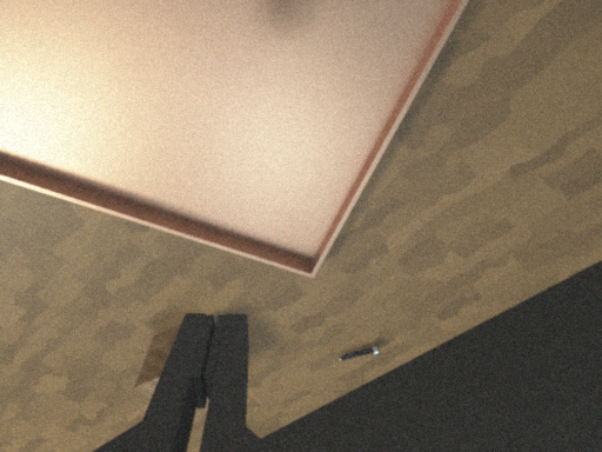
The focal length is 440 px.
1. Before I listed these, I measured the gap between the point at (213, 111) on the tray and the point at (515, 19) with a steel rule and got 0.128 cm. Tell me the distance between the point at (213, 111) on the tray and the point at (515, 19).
Roughly 0.128 m. The 0.128 cm figure must have the wrong number or unit.
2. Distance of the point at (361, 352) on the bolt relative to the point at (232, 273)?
0.1 m
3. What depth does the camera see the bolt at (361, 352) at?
0.284 m
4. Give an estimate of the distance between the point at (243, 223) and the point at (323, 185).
0.047 m
